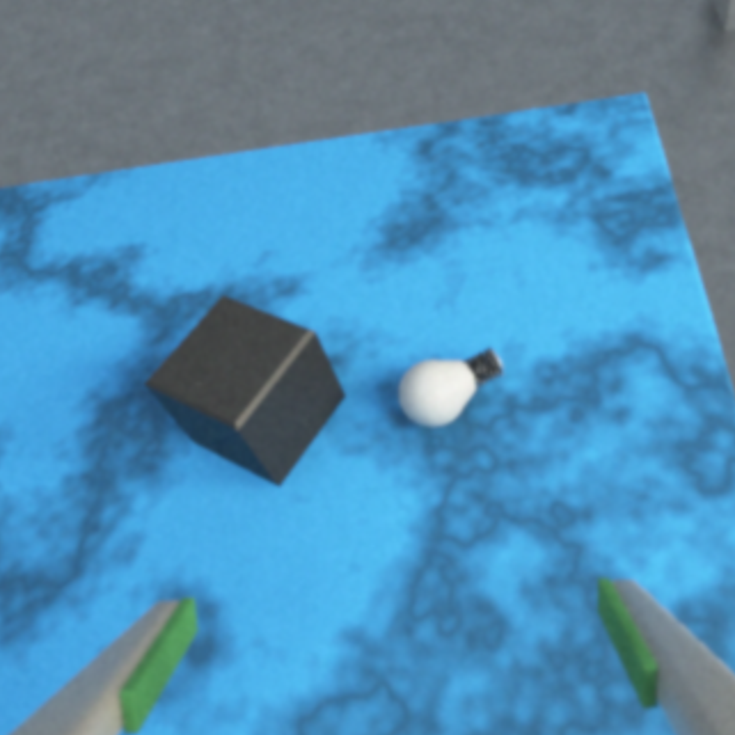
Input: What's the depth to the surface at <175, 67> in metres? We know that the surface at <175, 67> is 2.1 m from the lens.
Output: 2.1
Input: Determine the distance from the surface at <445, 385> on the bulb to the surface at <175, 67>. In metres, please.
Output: 2.09
